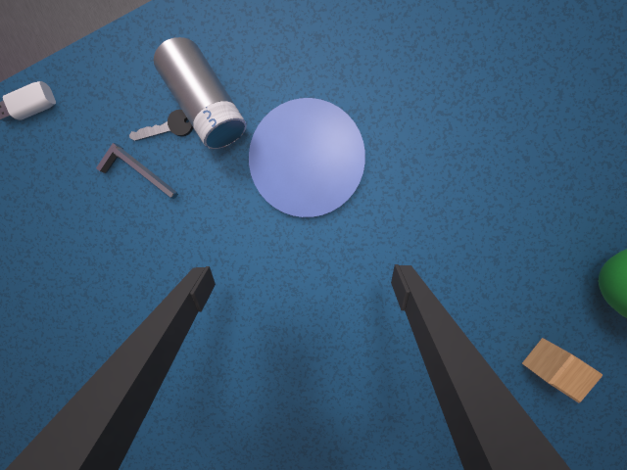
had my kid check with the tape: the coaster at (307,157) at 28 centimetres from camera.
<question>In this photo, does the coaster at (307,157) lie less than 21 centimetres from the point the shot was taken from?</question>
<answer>nope</answer>
